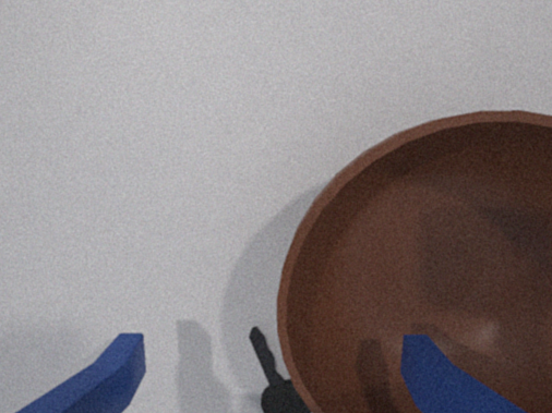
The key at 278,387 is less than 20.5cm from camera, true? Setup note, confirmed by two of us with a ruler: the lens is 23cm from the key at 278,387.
No.

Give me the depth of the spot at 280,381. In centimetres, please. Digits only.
23

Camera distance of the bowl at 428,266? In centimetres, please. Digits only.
20.9

